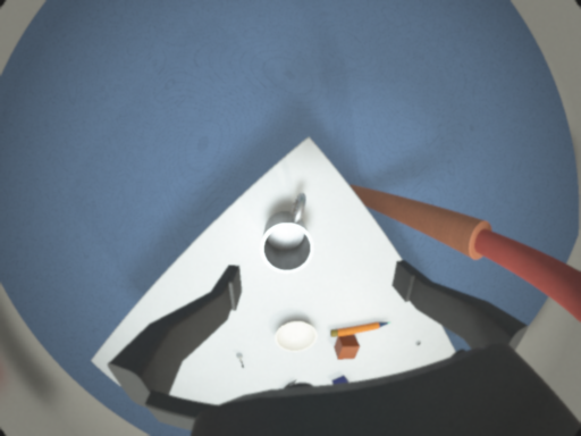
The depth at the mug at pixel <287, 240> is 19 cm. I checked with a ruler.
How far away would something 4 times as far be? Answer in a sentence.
It works out to 76 cm.
